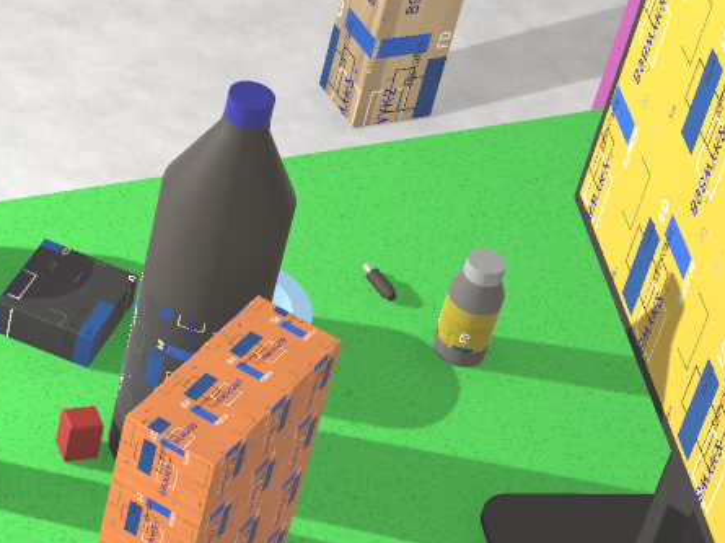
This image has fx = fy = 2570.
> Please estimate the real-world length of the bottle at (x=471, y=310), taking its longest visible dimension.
0.1 m
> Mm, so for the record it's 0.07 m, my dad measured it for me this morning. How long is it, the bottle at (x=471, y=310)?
0.07 m
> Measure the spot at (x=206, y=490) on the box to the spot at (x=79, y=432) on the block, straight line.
0.19 m
